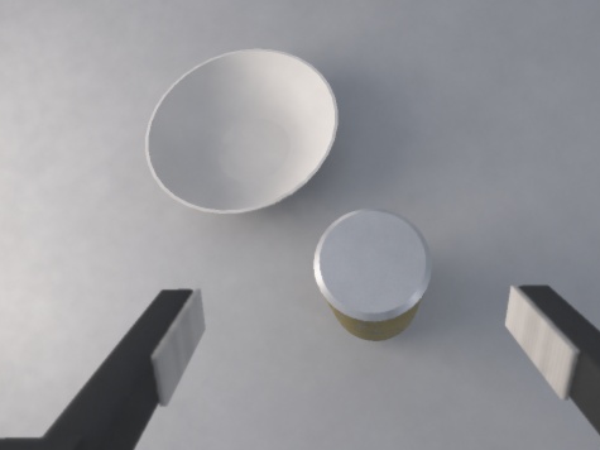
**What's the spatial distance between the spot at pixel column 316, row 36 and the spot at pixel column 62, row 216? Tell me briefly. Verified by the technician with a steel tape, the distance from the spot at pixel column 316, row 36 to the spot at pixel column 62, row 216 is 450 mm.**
450 mm, as you mentioned.

